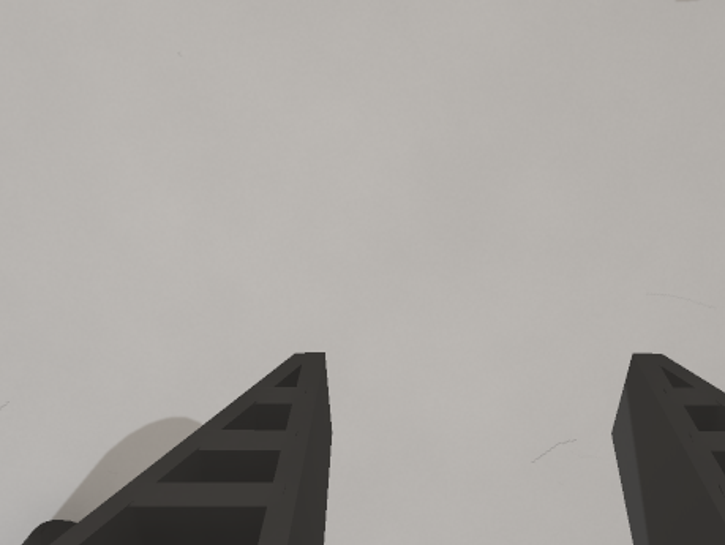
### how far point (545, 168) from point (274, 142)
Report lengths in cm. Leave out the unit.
6

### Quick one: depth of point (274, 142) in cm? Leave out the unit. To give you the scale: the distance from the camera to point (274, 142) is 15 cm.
15

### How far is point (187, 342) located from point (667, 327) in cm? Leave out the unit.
11

